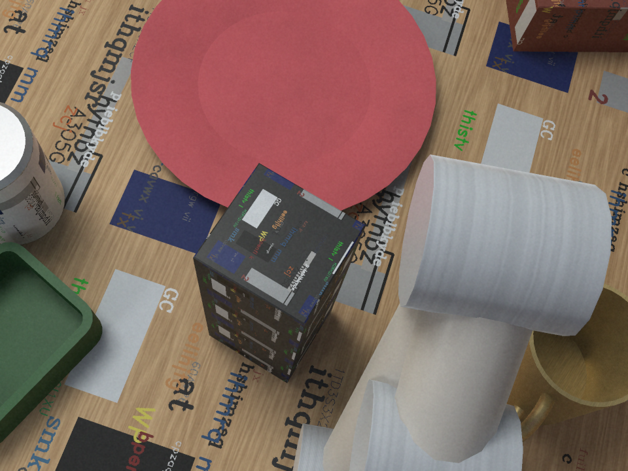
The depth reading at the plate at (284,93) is 69 centimeters.
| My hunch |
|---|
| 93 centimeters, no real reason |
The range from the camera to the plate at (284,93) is 69 centimeters.
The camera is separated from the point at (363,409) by 44 centimeters.
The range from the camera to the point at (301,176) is 66 centimeters.
